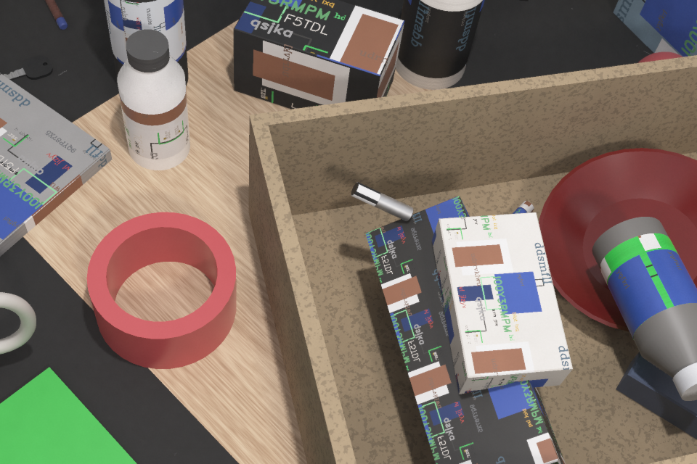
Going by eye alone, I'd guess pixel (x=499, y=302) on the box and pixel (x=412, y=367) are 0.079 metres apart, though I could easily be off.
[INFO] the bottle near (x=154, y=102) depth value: 0.7 metres
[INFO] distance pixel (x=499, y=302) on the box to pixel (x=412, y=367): 0.071 metres
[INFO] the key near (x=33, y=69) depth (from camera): 0.81 metres
